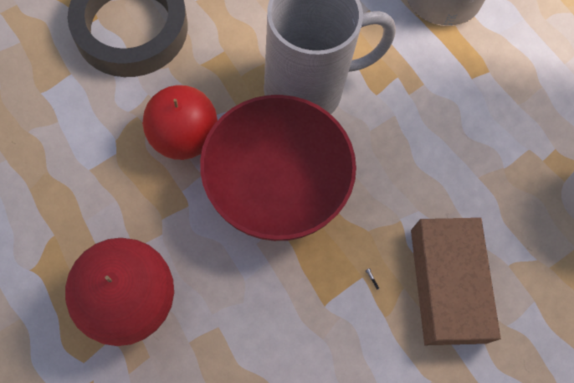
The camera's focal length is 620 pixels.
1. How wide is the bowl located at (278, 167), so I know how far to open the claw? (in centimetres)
The bowl located at (278, 167) has a width of 12.1 centimeters.
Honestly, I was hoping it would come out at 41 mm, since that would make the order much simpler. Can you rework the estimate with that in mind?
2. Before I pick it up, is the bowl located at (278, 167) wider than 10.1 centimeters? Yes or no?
Yes.
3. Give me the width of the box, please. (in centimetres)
The span of the box from edge to edge is 5.4 centimeters.
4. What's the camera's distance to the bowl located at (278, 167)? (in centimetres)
The distance from the camera to the bowl located at (278, 167) is 53.4 centimeters.
